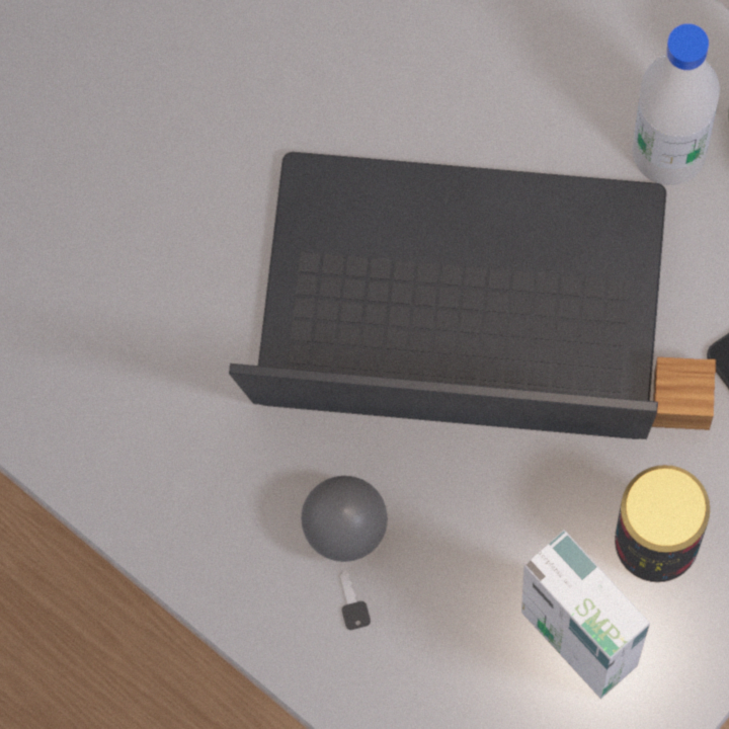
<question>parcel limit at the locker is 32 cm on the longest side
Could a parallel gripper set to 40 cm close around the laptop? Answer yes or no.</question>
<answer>Yes</answer>
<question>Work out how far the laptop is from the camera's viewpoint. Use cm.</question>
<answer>232 cm</answer>
